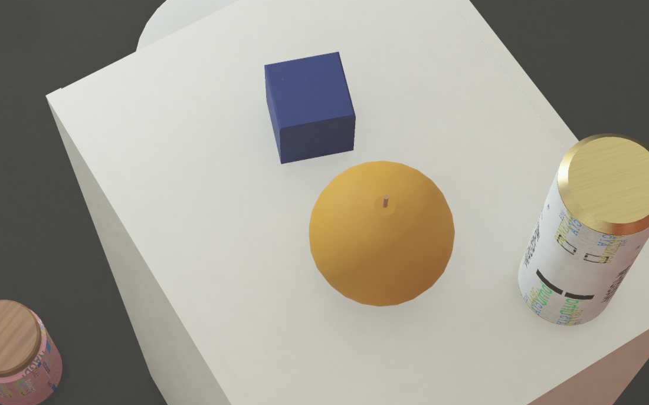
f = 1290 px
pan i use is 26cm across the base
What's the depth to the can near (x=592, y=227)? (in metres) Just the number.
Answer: 0.594
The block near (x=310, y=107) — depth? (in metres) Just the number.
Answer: 0.718
